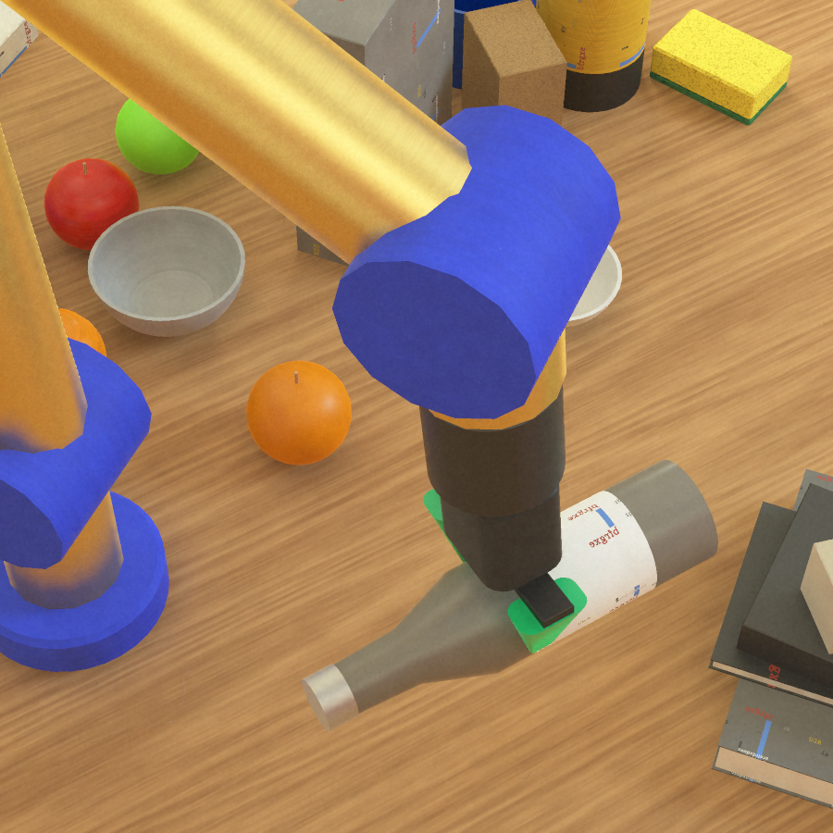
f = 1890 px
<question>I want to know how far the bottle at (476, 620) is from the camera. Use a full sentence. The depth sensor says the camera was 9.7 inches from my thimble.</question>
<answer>Relative to the camera, the bottle at (476, 620) sits at a depth of 38.3 inches.</answer>
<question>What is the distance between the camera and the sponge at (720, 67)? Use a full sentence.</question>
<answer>The distance between the lens and the sponge at (720, 67) is 58.6 inches.</answer>
